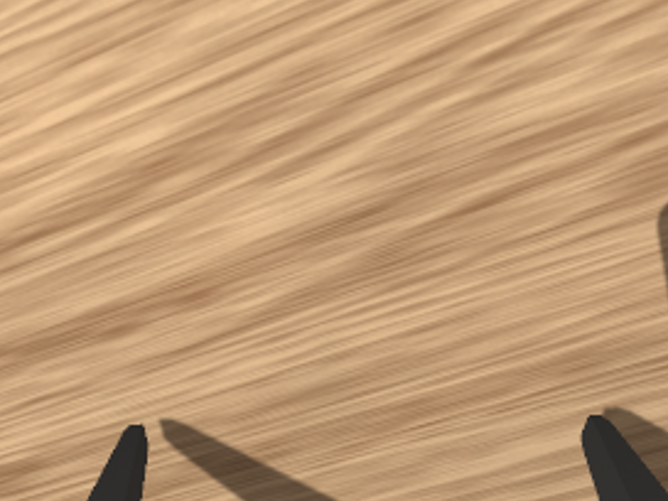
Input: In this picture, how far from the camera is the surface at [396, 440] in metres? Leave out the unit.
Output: 0.129
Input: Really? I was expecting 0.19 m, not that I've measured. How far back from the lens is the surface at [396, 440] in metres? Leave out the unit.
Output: 0.129
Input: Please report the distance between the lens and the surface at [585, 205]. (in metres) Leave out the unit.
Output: 0.095
